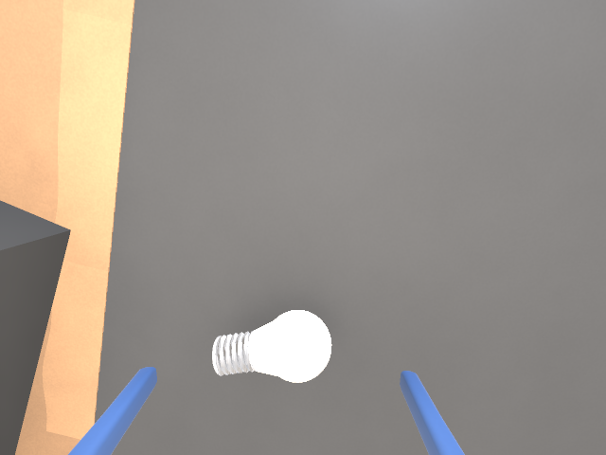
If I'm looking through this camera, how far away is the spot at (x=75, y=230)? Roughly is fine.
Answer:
4 in
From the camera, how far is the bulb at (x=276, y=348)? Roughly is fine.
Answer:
3 in
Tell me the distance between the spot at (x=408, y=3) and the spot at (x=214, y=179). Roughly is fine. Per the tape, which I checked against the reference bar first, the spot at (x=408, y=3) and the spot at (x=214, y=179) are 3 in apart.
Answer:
3 in
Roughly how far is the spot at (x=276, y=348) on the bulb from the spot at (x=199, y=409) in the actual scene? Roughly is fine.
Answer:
2 in
